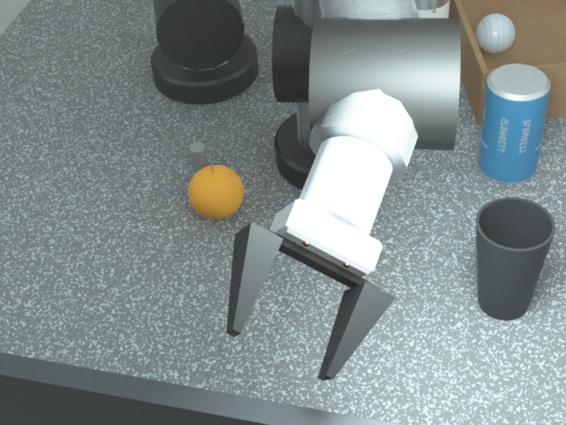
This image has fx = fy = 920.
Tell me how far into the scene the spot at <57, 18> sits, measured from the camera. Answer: 53.6 inches.
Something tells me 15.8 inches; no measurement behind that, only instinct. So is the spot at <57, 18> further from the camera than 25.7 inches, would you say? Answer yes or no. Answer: Yes.
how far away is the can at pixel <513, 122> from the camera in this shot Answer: 38.4 inches.
